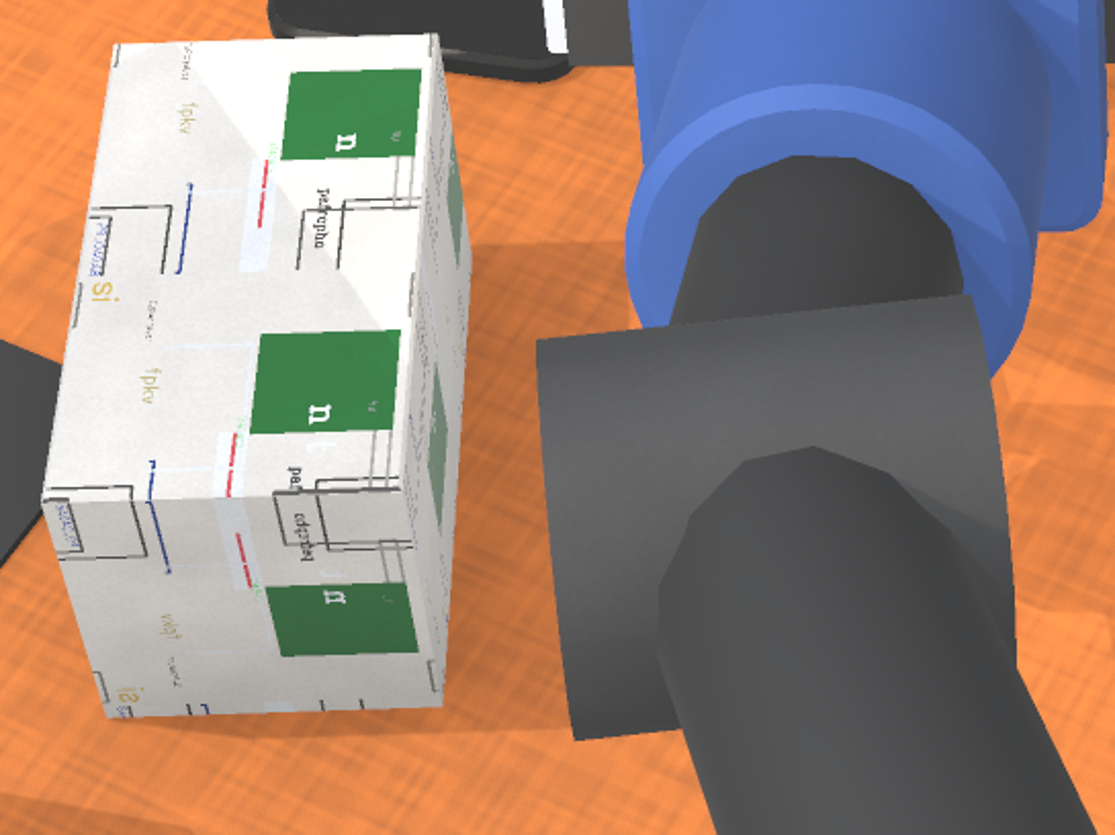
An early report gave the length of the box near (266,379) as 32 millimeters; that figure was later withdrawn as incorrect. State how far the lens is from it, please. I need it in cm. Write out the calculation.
True span ≈ 13.8 cm
Edges: (235, 713), (278, 39)
Apparent span = √((278 - 235)² + (713 - 39)²) = 675 px
Focal length ≈ 3720 px
Depth = focal length · true span / apparent span = 3720 · 13.8 / 675 = 76.1 cm
